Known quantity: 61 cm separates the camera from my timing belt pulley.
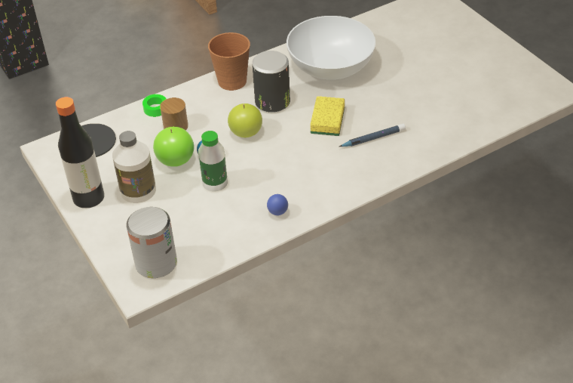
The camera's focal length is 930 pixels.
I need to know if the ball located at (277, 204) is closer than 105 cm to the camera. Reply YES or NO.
NO
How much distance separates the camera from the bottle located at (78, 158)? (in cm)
Approx. 167 cm
